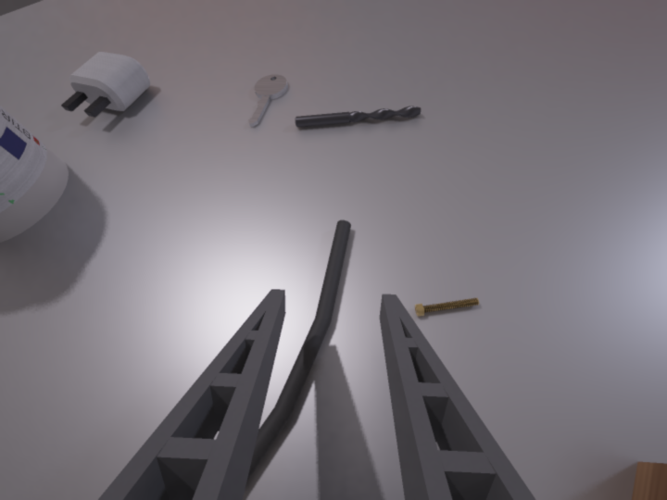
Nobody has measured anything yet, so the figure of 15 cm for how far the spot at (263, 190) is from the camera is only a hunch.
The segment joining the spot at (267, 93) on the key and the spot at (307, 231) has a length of 10.7 cm.
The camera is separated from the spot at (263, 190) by 17.3 cm.
